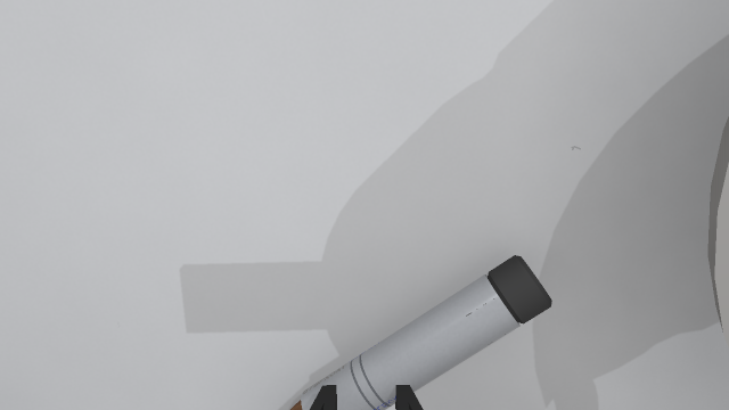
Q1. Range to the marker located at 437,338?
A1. 12.6 cm

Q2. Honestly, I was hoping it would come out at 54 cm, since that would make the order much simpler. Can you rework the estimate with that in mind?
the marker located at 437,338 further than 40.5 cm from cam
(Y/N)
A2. N

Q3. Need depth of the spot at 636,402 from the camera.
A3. 14.9 cm

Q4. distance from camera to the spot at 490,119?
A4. 12.5 cm

